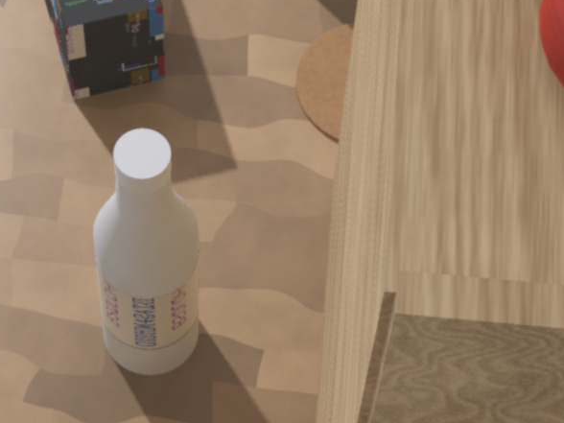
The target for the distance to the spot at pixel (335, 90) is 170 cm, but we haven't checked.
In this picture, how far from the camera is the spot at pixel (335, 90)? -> ~129.7 cm
